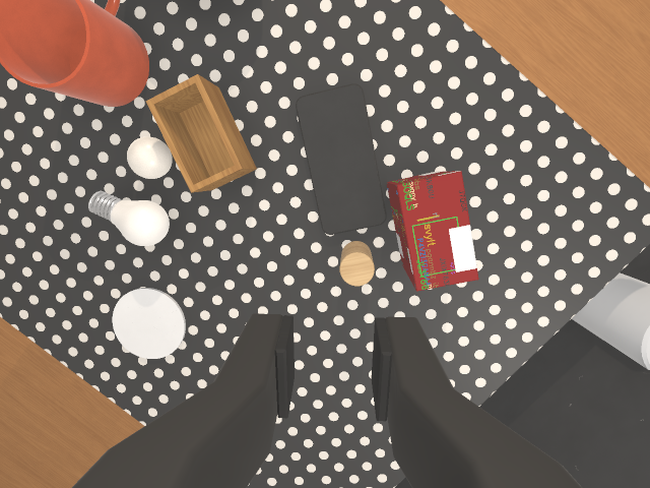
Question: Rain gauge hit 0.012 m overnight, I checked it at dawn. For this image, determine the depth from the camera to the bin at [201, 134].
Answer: approx. 0.41 m

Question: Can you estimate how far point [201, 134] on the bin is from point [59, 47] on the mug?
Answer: approx. 0.16 m

